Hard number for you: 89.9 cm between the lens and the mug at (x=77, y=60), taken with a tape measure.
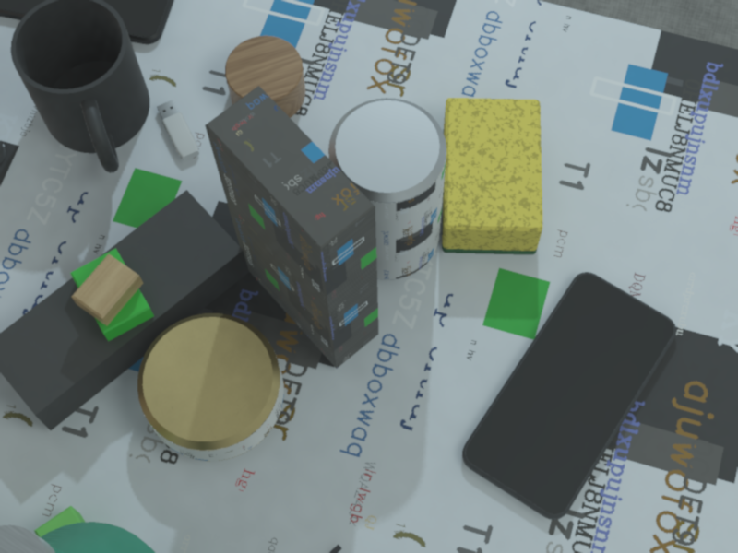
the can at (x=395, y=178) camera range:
72.3 cm.
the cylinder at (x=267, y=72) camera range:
86.5 cm.
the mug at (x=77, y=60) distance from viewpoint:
89.9 cm.
